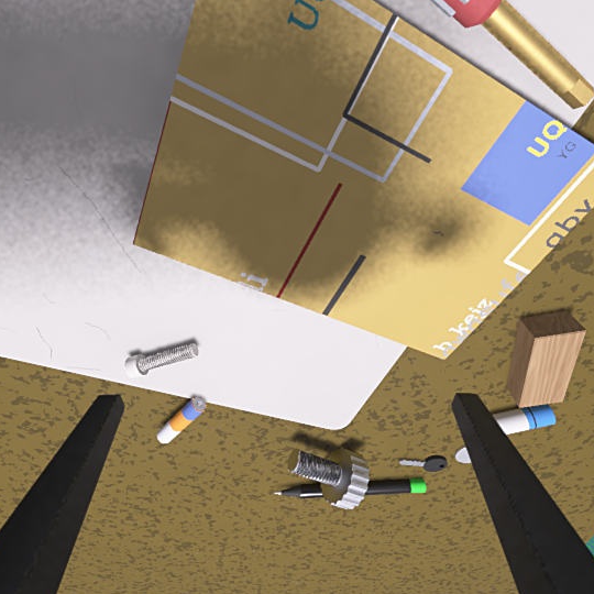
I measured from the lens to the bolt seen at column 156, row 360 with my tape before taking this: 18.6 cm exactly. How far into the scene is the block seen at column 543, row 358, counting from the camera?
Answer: The depth is 18.4 cm.
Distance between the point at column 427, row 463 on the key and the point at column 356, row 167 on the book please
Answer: It comes to 21.3 cm.
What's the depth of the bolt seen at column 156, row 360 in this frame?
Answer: You said it's 18.6 cm.
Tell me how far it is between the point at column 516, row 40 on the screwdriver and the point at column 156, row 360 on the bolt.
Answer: It comes to 18.5 cm.
